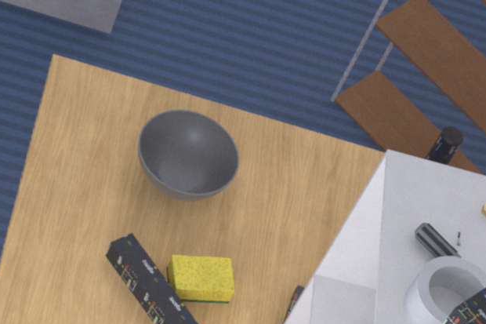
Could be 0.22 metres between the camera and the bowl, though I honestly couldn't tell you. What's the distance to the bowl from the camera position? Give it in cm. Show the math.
Real size ≈ 16.4 cm
Endpoints: (138, 155), (238, 155)
Size in the image = 238 - 138 = 100 px
Focal length ≈ 1790 px
Depth = focal length · real size / size in the image = 1790 · 16.4 / 100 = 293.6 cm
